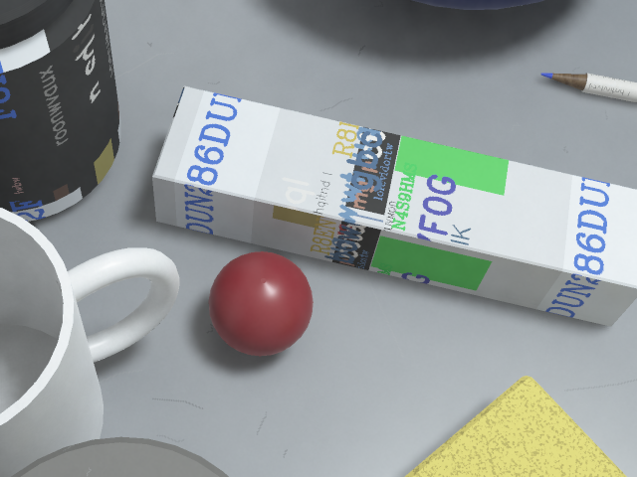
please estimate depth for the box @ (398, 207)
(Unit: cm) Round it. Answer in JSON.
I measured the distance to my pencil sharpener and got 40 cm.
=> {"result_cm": 39}
